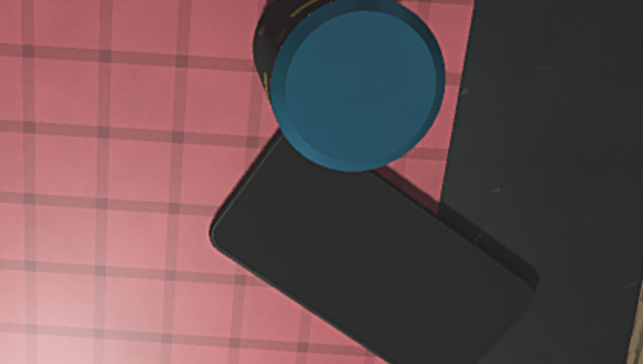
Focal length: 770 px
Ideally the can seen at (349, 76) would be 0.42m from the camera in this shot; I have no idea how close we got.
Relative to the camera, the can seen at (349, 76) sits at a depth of 0.24m.
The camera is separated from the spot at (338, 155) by 0.24m.
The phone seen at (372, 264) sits 0.39m from the camera.
